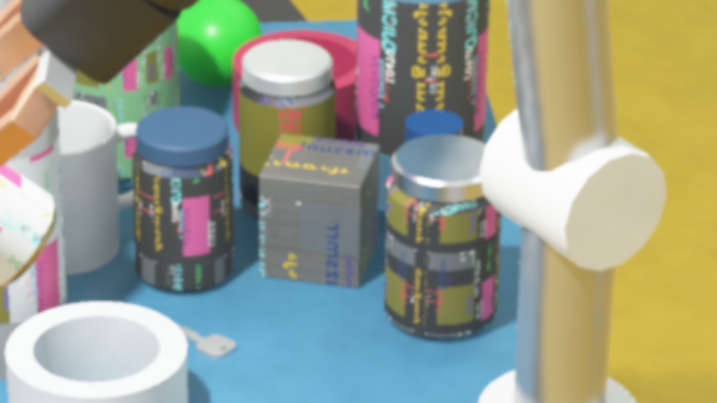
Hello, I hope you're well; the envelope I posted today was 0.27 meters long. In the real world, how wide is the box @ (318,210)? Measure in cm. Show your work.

Distance ≈ 182.6 cm
Opposite edges: (260, 204), (377, 217)
Apparent span = √((377 - 260)² + (217 - 204)²) = 118 px
Focal length ≈ 2850 px
Physical span = distance × apparent span / focal length = 182.6 × 118 / 2850 = 7.6 cm
